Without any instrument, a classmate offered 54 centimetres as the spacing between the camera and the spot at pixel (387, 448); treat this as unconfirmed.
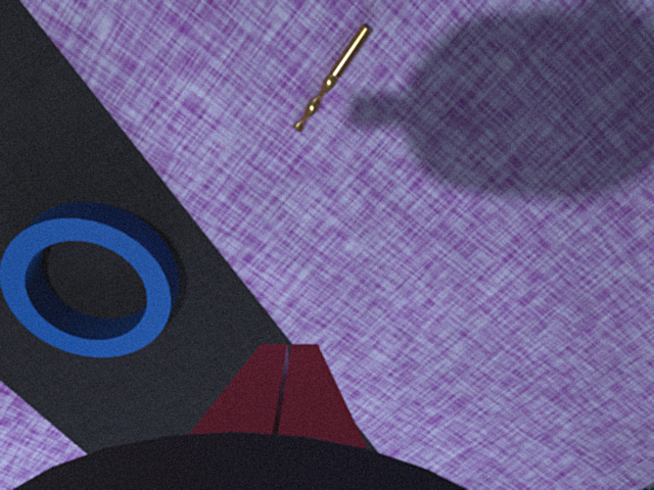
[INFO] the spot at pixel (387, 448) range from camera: 46 centimetres
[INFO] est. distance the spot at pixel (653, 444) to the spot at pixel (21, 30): 55 centimetres
